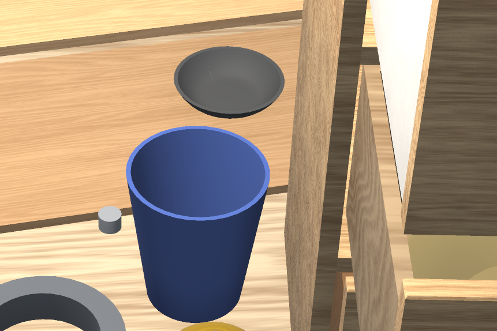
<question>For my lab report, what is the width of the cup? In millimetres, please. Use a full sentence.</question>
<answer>In reality, the cup is 79 mm wide.</answer>
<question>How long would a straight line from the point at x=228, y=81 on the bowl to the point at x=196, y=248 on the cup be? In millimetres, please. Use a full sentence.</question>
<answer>In the real scene, the point at x=228, y=81 on the bowl and the point at x=196, y=248 on the cup are separated by 262 mm, point to point.</answer>
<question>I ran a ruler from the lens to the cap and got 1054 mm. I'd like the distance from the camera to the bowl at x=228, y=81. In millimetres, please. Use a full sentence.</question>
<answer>The depth of the bowl at x=228, y=81 is 1177 mm.</answer>
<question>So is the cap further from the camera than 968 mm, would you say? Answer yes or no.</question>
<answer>yes</answer>
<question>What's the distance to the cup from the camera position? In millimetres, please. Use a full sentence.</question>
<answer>The cup is at a depth of 940 mm.</answer>
